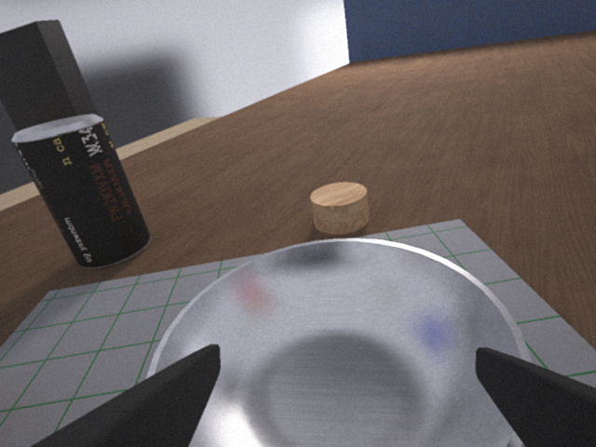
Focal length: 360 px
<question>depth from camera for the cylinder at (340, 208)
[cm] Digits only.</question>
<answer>29</answer>
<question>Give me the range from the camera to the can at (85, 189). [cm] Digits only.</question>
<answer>28</answer>
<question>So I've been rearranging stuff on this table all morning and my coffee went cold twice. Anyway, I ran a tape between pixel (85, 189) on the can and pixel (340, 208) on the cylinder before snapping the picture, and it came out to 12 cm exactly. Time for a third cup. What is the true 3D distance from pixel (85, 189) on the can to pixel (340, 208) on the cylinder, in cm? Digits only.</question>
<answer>12</answer>
